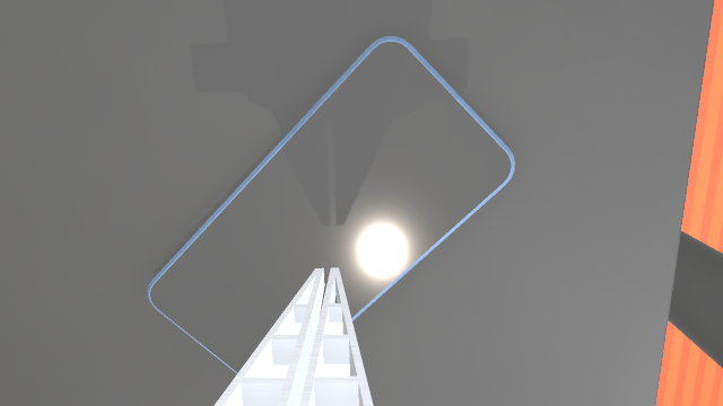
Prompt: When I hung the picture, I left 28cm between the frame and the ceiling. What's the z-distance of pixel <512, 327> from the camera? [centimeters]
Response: The camera sees pixel <512, 327> at a depth of 21.4 cm.

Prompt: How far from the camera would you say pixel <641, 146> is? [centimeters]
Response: Pixel <641, 146> has a depth from the camera of 18.8 cm.

